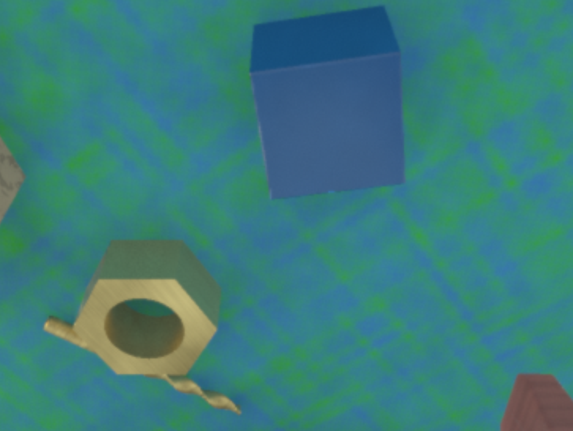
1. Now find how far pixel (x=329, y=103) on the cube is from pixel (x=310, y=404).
Around 4.5 inches
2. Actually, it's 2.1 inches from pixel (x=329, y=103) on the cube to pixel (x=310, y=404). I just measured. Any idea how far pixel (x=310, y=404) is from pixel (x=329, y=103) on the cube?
2.1 inches
